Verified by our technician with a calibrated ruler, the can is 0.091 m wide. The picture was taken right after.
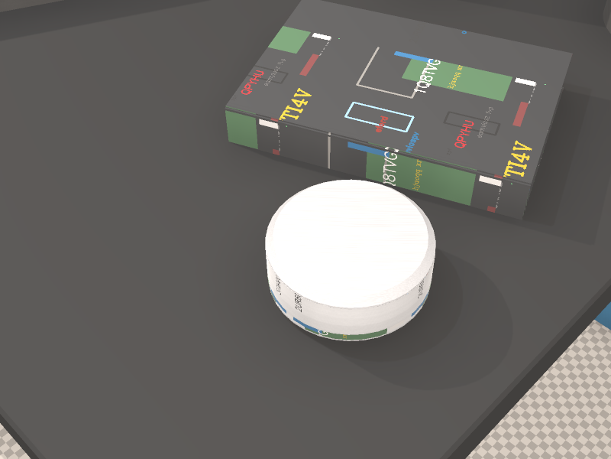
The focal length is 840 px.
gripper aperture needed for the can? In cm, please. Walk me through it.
Real span ≈ 9.1 cm (given)
Answer: 9.1 cm
